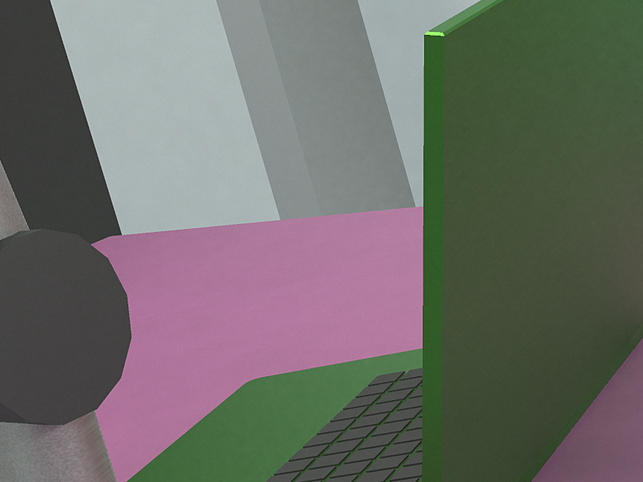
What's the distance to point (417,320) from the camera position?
Approximately 142.8 centimeters.

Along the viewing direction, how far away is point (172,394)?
Approximately 141.9 centimeters.

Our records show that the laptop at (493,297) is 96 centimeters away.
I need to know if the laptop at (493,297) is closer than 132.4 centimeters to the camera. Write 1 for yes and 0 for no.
1

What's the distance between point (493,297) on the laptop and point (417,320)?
Approximately 46.9 centimeters.

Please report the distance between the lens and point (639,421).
Approximately 108.9 centimeters.

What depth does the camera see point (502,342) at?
Approximately 98 centimeters.

